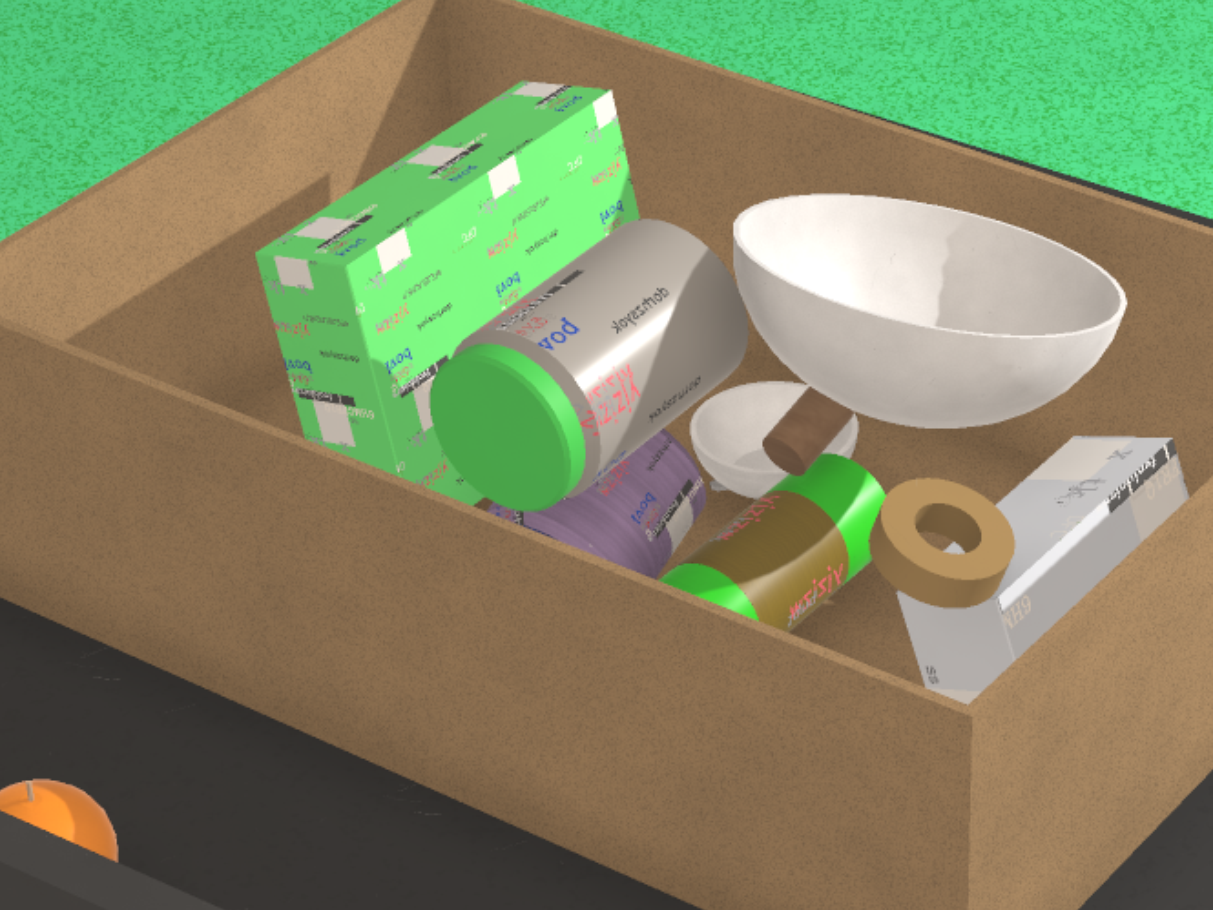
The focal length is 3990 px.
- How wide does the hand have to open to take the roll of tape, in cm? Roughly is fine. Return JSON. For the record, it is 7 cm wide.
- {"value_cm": 7}
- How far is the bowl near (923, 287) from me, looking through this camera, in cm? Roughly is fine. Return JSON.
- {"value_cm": 227}
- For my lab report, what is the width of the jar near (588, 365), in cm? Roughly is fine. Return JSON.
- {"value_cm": 10}
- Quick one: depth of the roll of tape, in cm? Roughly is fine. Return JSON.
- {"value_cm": 202}
